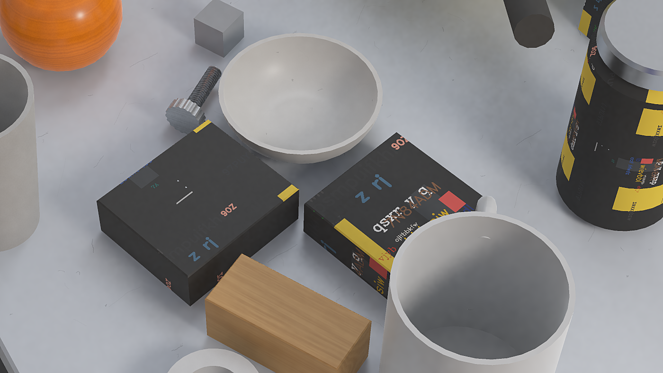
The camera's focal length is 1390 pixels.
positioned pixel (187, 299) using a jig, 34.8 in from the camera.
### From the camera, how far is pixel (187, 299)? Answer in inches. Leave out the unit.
34.8

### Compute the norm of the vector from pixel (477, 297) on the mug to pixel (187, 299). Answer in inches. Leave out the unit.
7.2

